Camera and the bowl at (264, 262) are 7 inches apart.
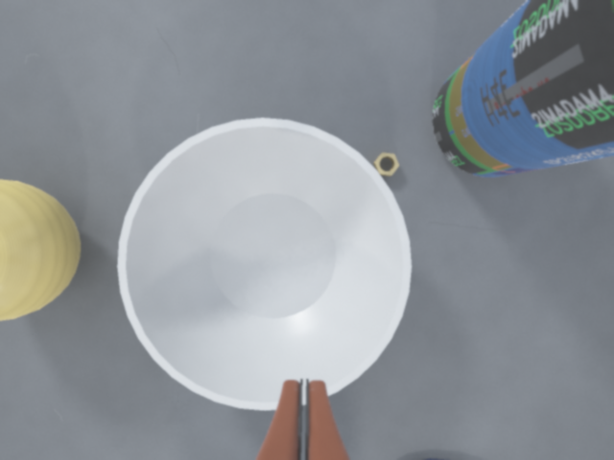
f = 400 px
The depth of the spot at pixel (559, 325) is 7 inches.
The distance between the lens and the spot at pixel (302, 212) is 7 inches.
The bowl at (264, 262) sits 7 inches from the camera.
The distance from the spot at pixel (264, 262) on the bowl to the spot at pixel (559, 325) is 5 inches.
